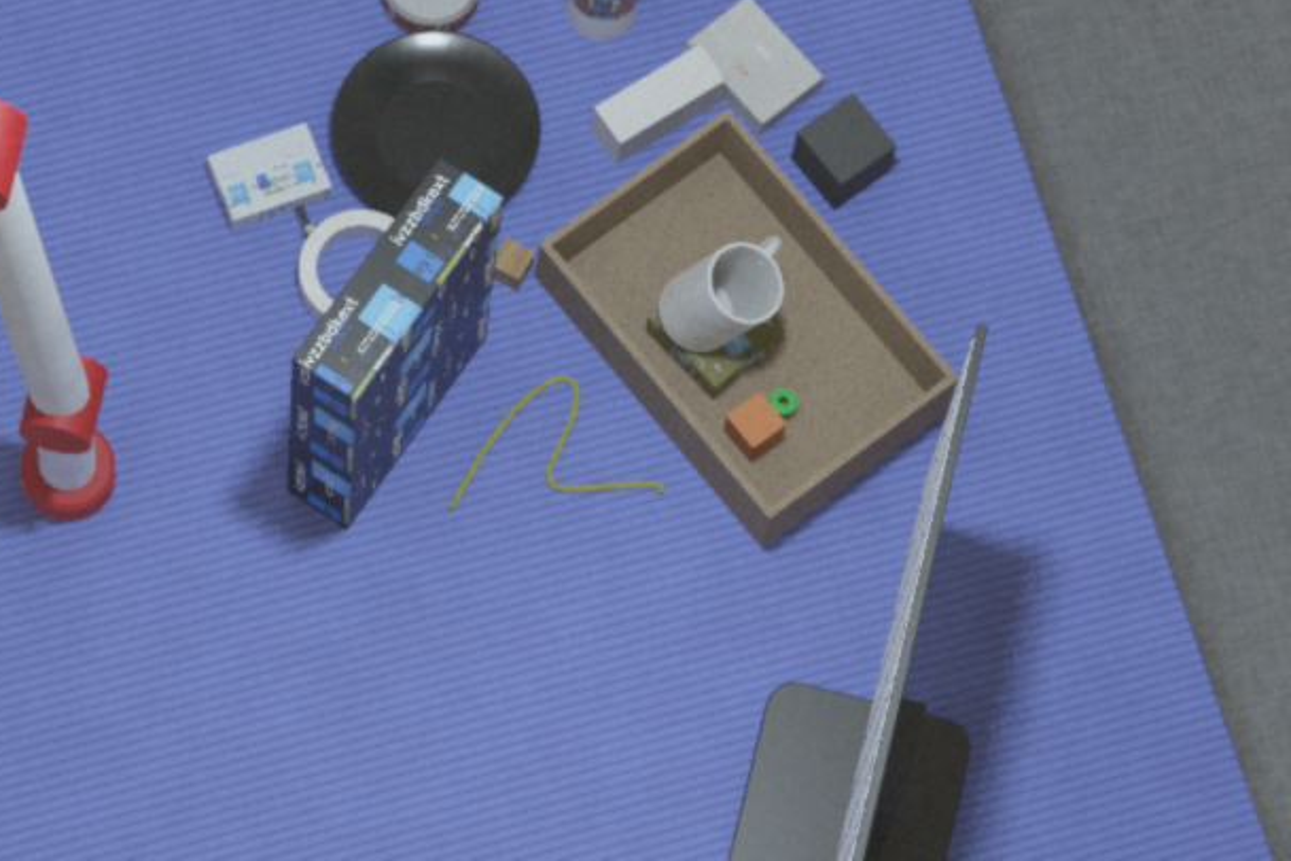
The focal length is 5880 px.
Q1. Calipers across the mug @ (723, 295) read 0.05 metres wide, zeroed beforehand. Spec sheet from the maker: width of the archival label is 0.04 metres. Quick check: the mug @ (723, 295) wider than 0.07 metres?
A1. no

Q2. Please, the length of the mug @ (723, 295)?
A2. approx. 0.08 metres

